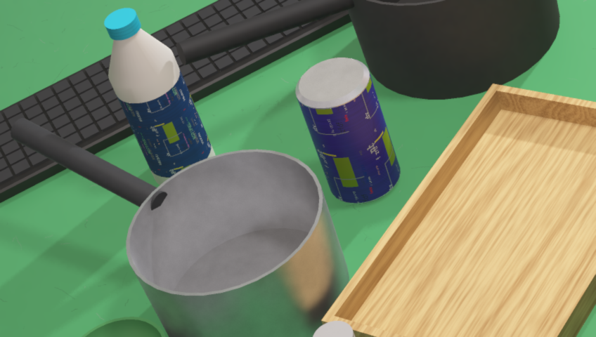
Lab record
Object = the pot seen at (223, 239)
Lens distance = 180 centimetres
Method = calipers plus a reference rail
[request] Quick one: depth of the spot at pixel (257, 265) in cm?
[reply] 176 centimetres
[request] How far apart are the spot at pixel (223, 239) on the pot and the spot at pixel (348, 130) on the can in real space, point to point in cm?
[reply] 20 centimetres
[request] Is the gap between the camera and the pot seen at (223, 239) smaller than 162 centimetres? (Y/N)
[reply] N
